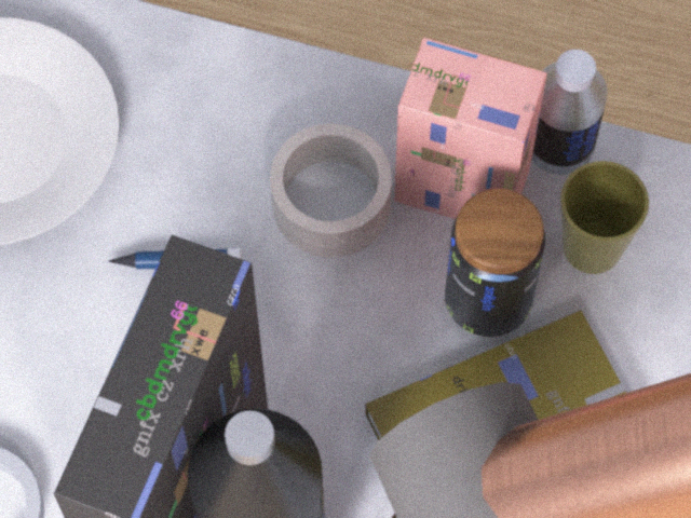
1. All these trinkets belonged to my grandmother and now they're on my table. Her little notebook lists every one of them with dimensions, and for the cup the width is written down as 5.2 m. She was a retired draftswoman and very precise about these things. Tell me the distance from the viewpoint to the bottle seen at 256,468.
1.29 m
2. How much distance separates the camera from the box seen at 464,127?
1.52 m
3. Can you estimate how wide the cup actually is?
About 0.07 m, going by the photo. Is 5.2 m a typo?
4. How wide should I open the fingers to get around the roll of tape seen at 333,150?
0.09 m
